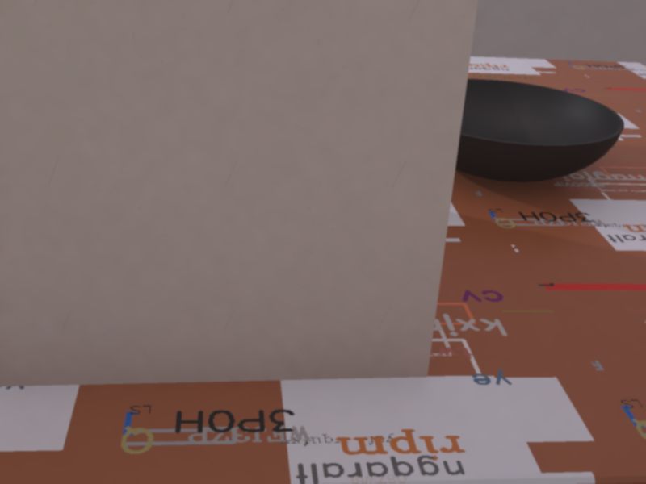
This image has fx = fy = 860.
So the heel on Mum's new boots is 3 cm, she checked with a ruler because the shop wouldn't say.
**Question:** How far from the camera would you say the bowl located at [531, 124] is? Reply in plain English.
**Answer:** The z-distance from the camera to the bowl located at [531, 124] is 79 cm.

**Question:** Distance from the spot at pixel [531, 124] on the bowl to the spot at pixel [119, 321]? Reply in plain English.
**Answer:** As the crow flies, the spot at pixel [531, 124] on the bowl to the spot at pixel [119, 321] is 50 cm.

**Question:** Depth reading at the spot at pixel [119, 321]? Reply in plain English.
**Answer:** Along the camera's viewing axis, the spot at pixel [119, 321] is 40 cm out.

